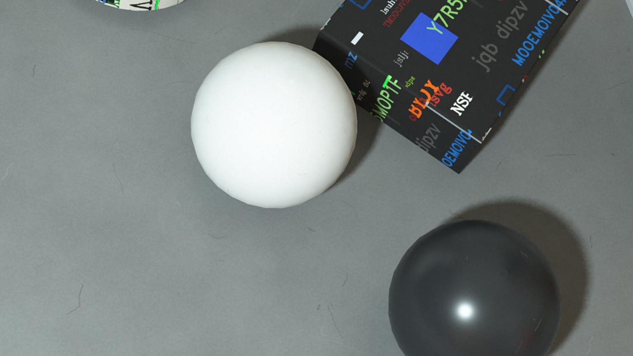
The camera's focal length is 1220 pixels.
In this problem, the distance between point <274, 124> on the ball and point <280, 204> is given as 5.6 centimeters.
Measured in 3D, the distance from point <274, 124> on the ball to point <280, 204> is 5.6 centimeters.
